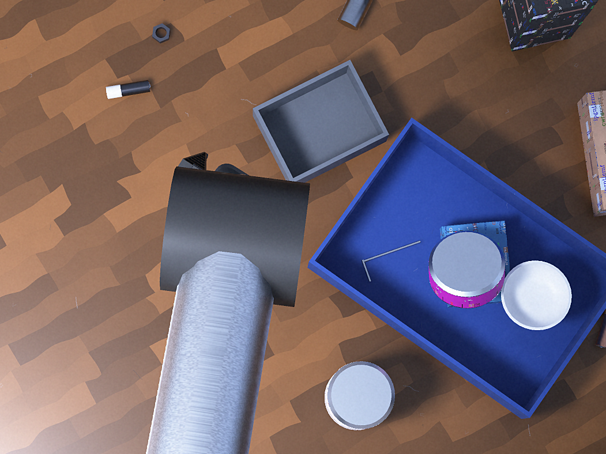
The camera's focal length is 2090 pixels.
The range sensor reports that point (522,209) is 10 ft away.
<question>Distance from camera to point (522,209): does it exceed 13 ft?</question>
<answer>No.</answer>
